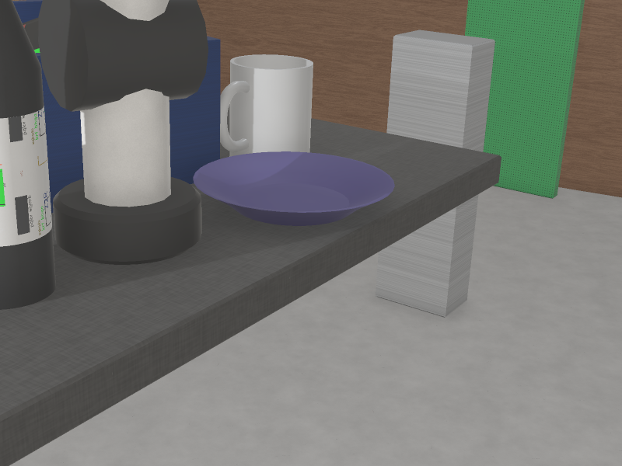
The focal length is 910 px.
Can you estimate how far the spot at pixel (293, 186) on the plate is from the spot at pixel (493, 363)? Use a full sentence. The direct distance between the spot at pixel (293, 186) on the plate and the spot at pixel (493, 363) works out to 53 inches.
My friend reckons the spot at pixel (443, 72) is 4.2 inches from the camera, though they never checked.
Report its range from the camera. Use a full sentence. The distance between the lens and the spot at pixel (443, 72) is 80 inches.
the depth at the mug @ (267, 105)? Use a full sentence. The mug @ (267, 105) is at a depth of 31.4 inches.
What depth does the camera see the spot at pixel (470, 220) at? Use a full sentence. The spot at pixel (470, 220) sits 86.6 inches from the camera.
